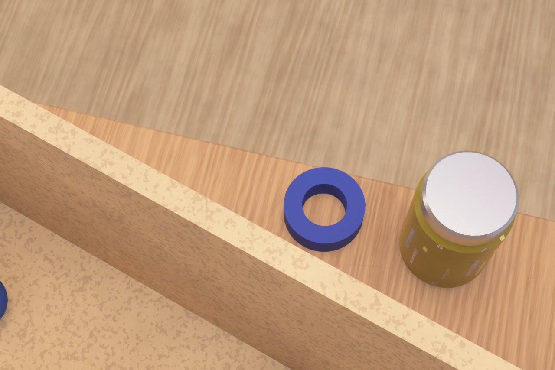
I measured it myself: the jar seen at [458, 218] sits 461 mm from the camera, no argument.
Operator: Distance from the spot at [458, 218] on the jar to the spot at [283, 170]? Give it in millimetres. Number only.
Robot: 140
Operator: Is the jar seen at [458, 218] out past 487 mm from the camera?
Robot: no
